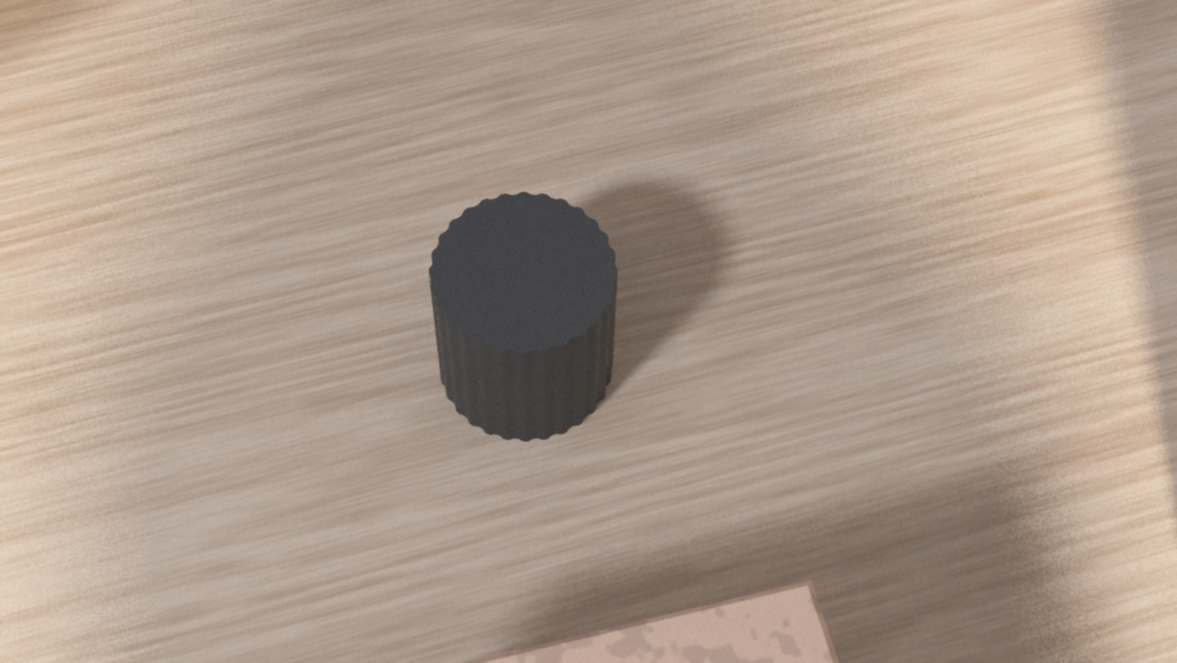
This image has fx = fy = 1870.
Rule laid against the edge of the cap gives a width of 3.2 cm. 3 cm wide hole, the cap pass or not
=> No
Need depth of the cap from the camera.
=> 32.4 cm
